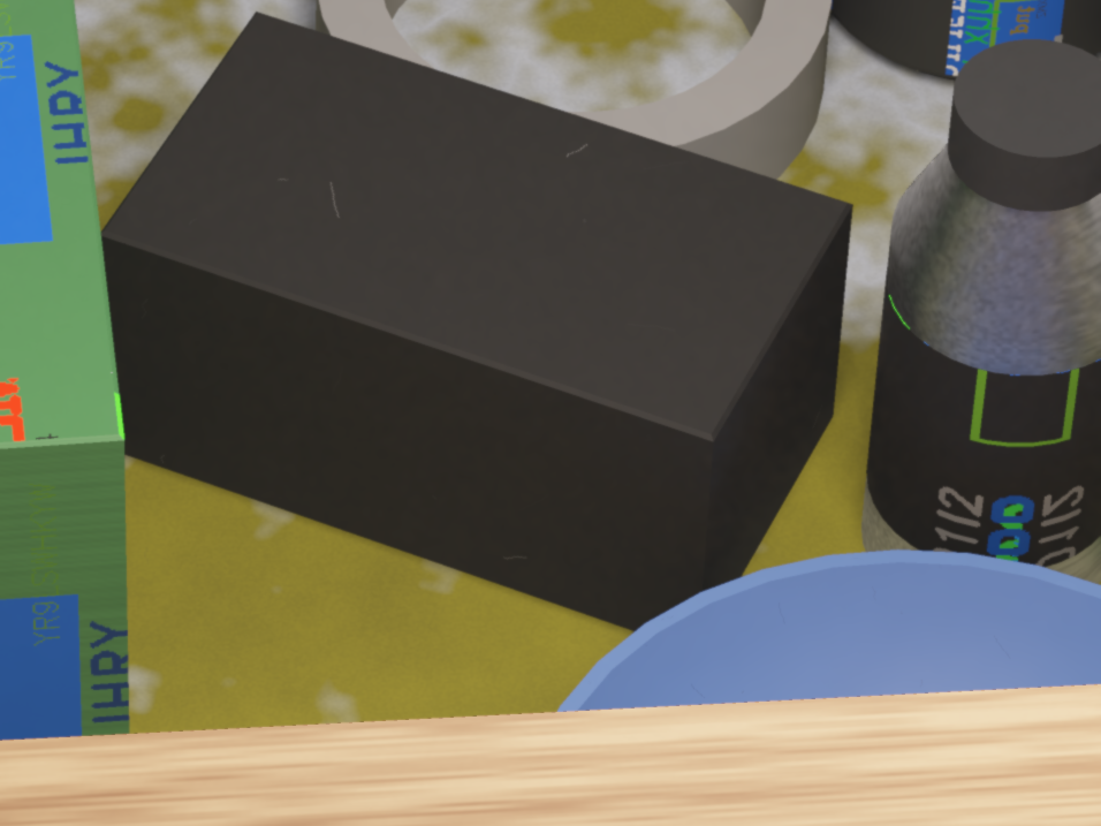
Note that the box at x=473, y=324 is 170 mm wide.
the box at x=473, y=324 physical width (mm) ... 170
